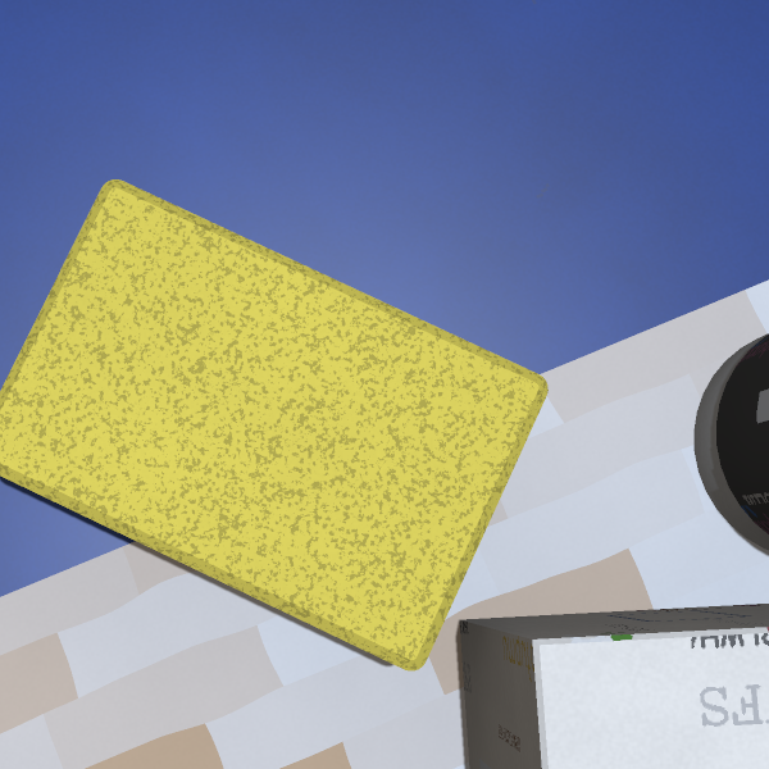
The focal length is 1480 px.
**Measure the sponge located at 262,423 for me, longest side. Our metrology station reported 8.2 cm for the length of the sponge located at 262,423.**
8.2 cm

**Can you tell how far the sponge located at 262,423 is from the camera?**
24.4 cm

